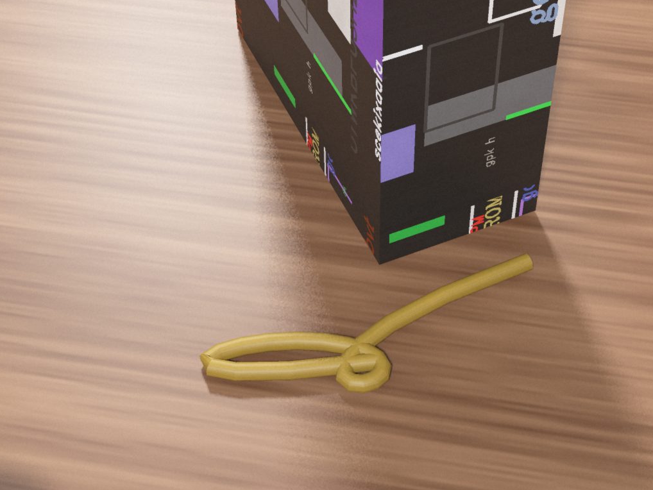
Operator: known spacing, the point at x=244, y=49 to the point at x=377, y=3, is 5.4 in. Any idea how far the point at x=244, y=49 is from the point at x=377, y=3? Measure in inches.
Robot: 5.4 in.
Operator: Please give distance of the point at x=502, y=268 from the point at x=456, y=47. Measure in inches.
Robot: Around 2.9 in.
